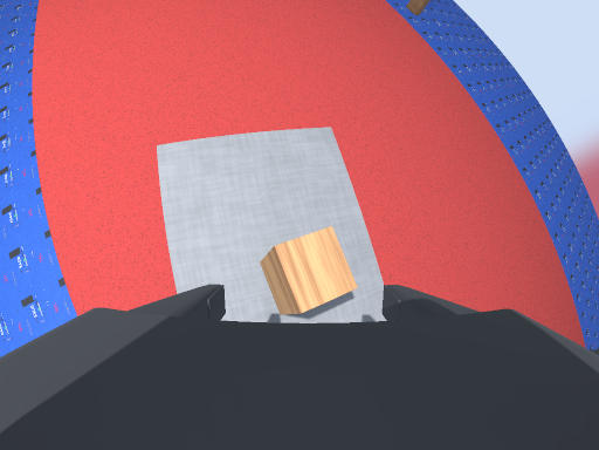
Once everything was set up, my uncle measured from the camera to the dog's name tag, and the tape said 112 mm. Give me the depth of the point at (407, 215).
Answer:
~419 mm
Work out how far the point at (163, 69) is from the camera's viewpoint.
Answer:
~378 mm
